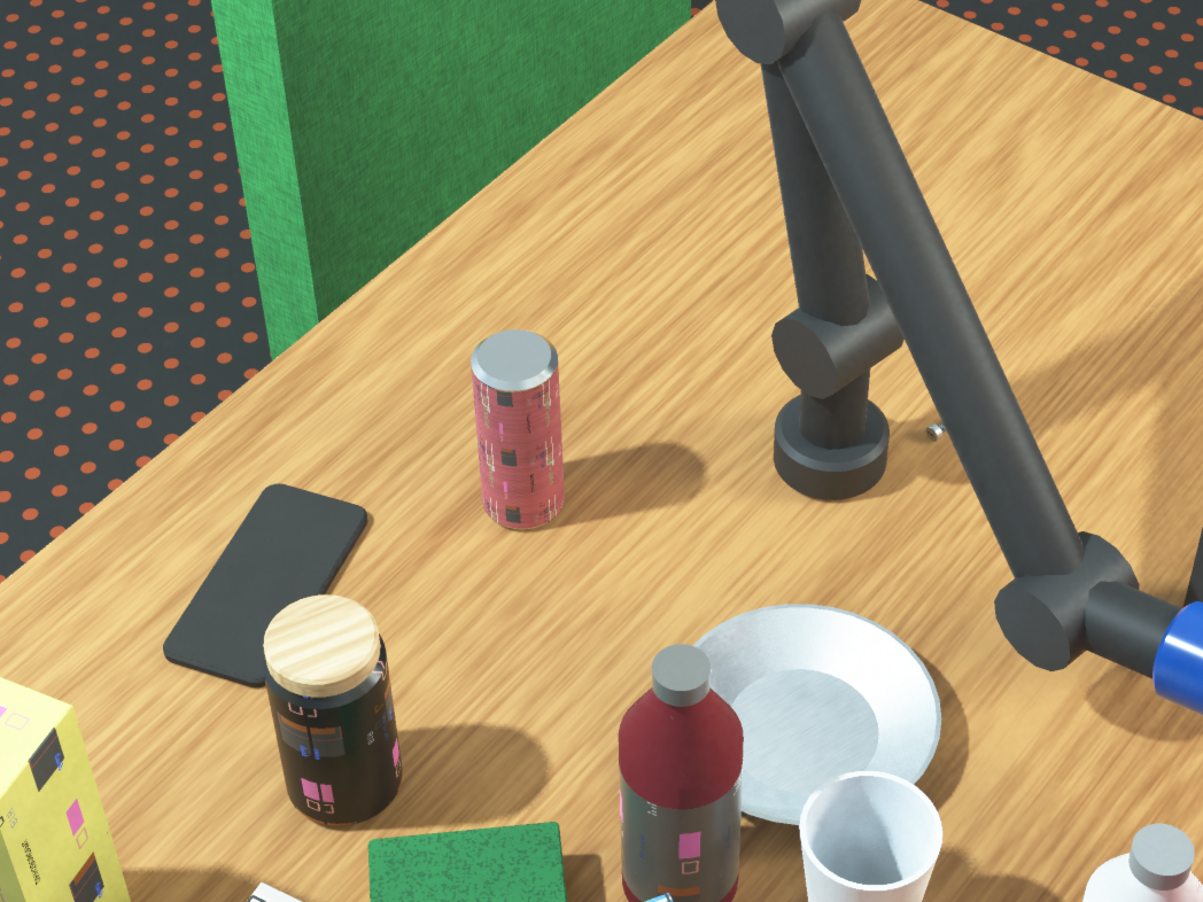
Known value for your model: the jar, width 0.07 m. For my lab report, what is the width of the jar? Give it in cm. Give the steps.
Real size = 7.0 cm (as stated)
No estimate is needed, so the answer is 7.0 cm.
